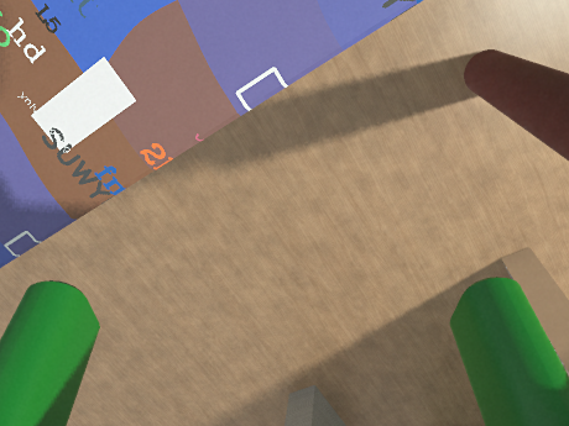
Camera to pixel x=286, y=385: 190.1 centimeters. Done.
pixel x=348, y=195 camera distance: 146.2 centimeters
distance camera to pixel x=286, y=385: 190.1 centimeters
